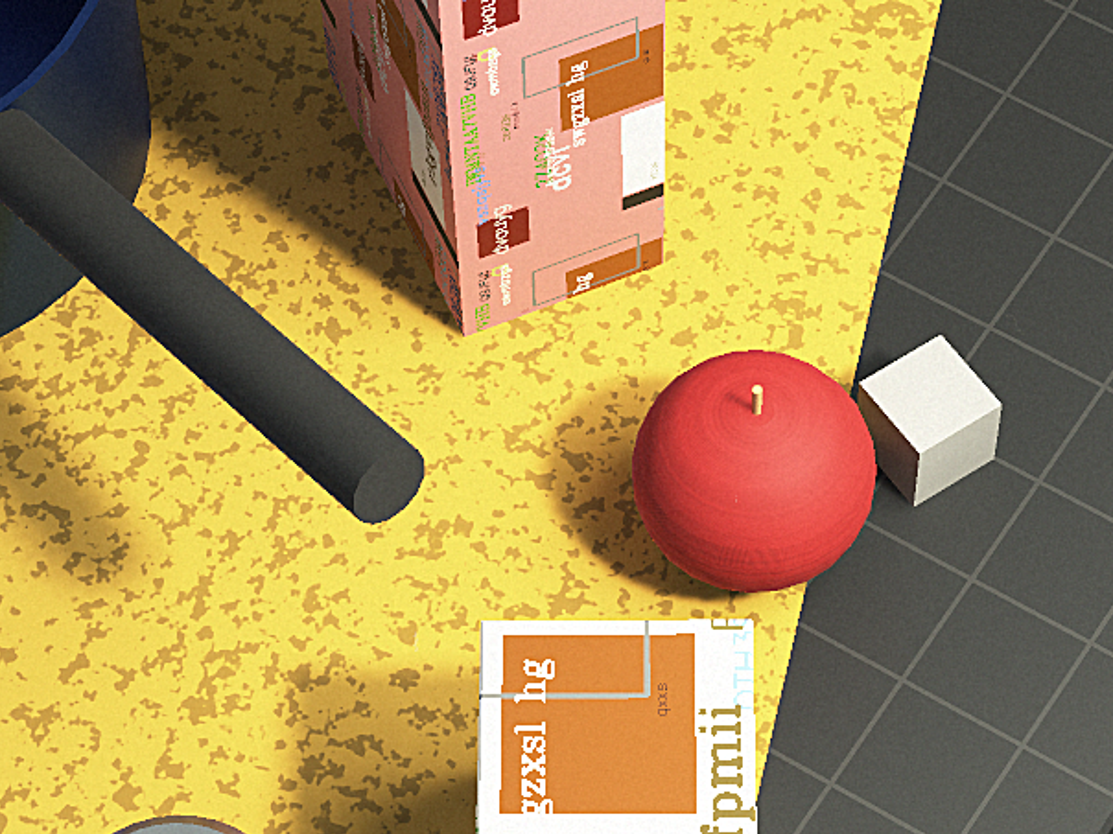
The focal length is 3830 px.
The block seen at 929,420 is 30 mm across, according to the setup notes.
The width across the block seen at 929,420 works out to 30 mm.
